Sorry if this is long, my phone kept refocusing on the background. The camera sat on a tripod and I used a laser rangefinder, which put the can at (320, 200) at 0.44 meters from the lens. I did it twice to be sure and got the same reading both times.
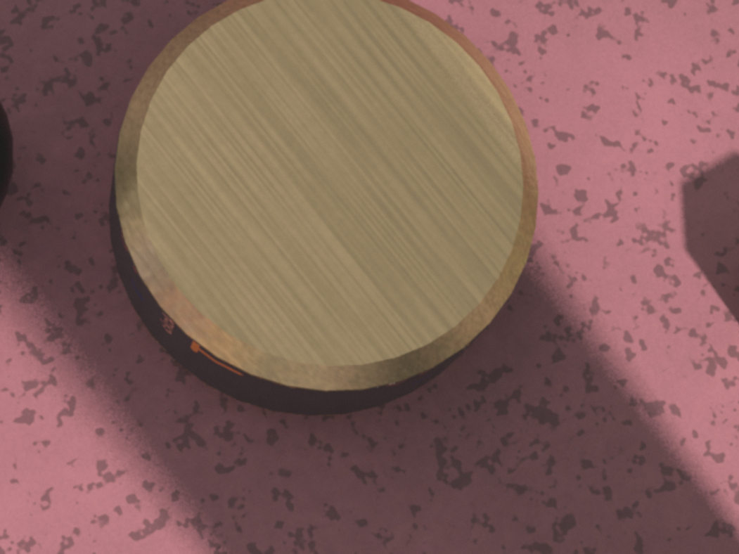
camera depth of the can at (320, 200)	0.44 meters.
